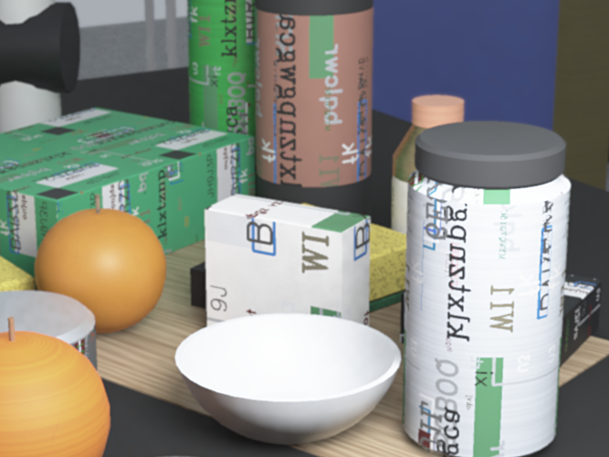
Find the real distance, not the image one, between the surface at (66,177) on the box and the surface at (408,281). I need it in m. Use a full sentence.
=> From the surface at (66,177) on the box to the surface at (408,281) it is 0.308 meters.
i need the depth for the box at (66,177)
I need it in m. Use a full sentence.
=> The depth of the box at (66,177) is 0.893 meters.
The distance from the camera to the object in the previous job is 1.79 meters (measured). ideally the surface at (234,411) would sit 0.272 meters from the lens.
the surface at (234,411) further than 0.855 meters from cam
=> no
